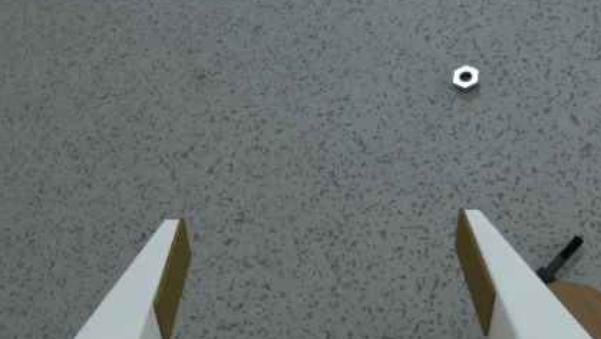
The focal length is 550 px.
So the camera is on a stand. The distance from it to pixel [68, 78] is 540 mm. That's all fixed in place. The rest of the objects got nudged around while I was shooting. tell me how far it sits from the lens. 540 mm
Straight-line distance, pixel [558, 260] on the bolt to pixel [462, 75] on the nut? 147 mm
